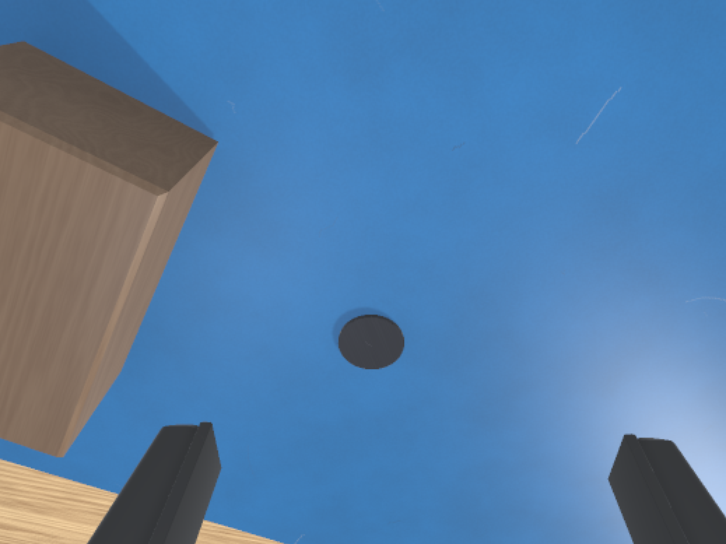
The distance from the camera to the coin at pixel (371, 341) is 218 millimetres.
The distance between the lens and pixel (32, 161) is 135 millimetres.
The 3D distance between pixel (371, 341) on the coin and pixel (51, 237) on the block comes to 121 millimetres.
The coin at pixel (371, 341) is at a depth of 218 millimetres.
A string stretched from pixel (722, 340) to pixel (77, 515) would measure 331 millimetres.
